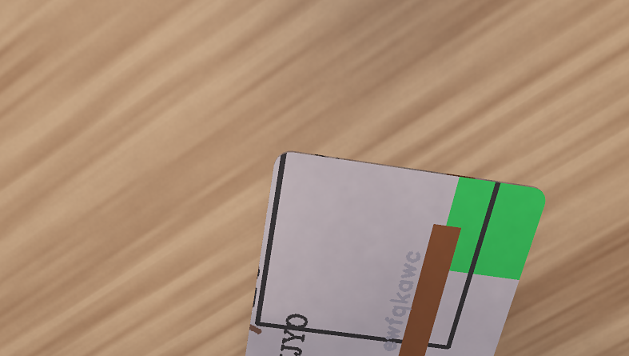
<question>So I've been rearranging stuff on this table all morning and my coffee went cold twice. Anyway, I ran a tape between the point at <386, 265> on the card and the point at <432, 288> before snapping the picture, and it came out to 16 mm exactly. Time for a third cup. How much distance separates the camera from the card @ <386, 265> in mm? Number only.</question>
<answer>174</answer>
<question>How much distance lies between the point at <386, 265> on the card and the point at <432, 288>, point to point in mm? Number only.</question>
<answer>16</answer>
